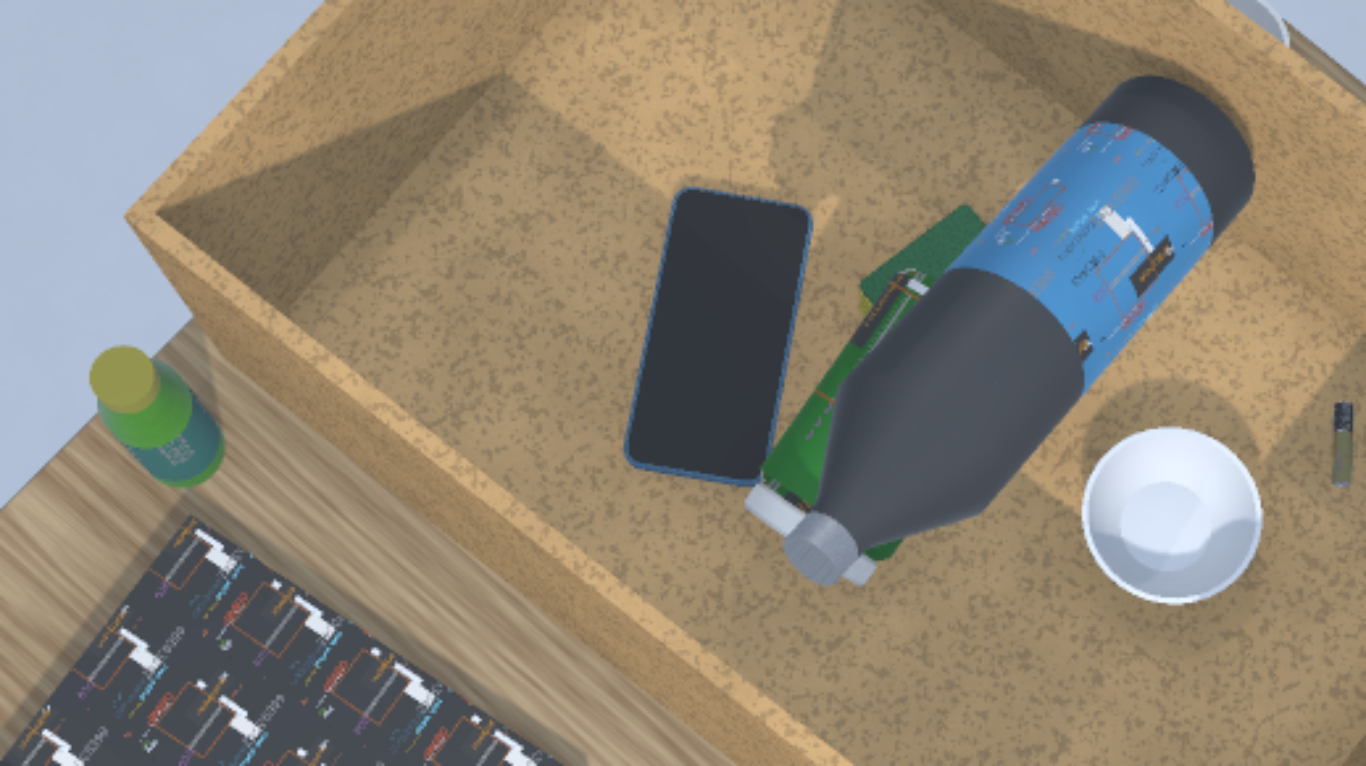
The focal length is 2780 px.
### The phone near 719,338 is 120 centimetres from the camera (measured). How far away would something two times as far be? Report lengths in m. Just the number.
2.4

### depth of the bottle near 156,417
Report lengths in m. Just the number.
1.09

